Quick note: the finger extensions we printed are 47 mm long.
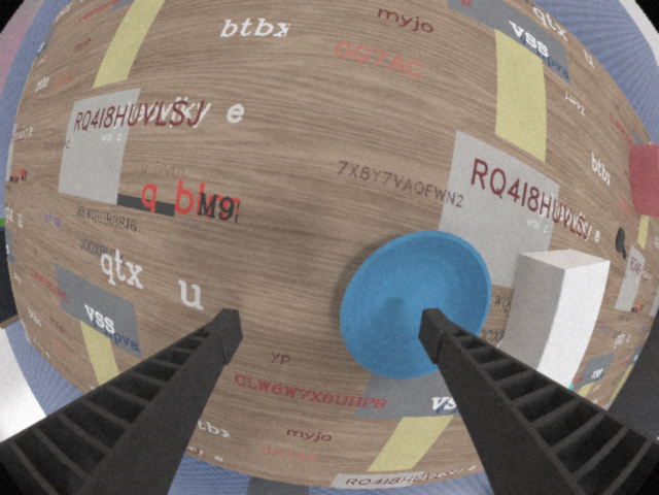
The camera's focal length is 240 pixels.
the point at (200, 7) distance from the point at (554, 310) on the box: 313 mm
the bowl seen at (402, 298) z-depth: 135 mm
